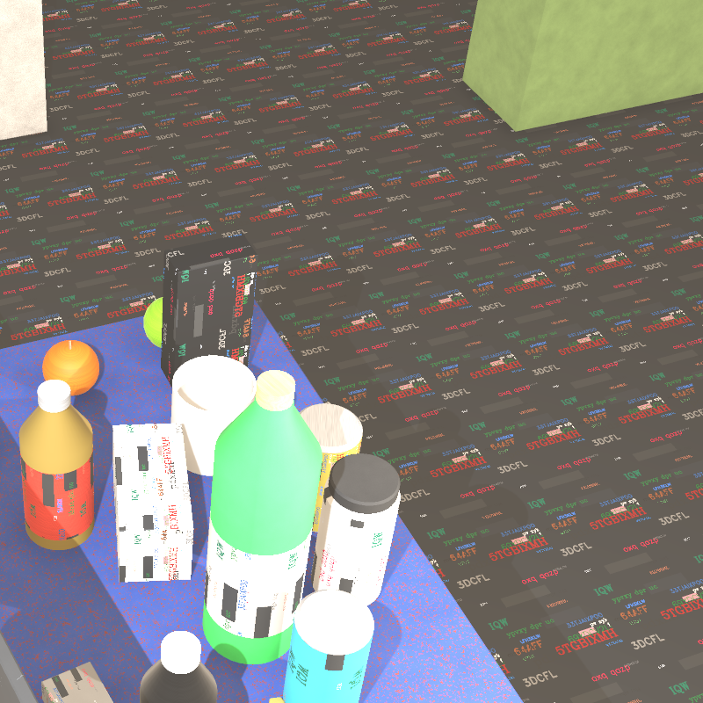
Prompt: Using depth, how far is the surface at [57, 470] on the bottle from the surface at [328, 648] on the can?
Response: My estimate is 12 in.

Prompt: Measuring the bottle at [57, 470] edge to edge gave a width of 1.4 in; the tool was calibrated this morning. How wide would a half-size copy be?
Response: That would be 0.7 in.

